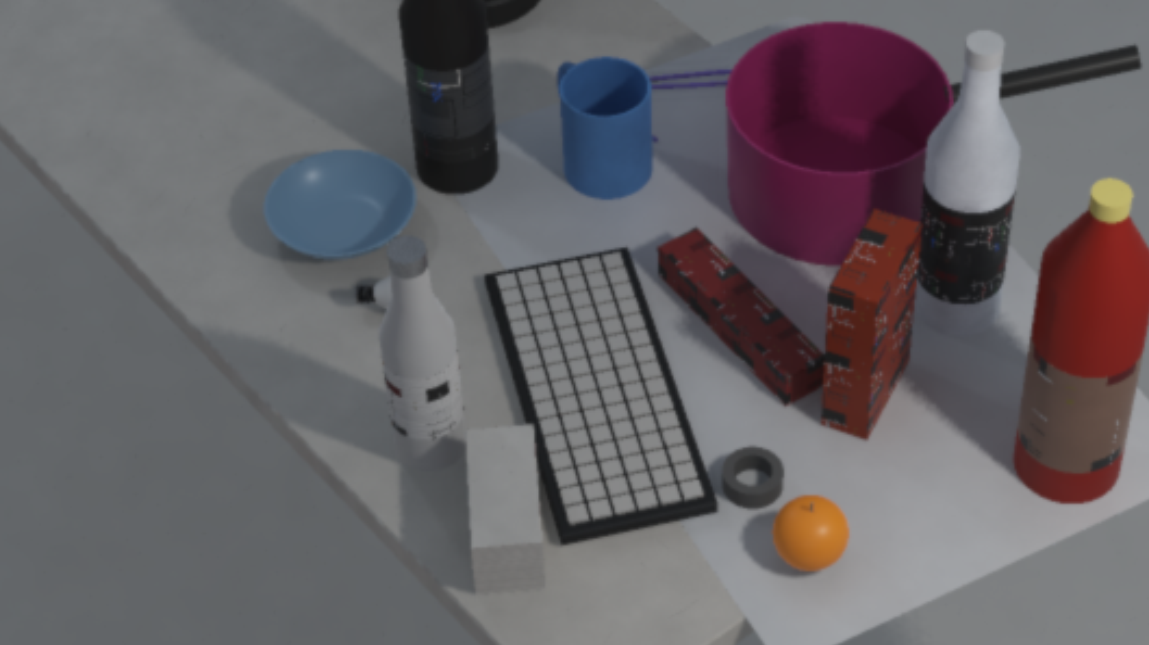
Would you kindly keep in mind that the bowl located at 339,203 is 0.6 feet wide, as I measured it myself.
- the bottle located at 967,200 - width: 0.3 feet
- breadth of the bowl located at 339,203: 0.6 feet
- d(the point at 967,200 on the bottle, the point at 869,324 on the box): 0.7 feet
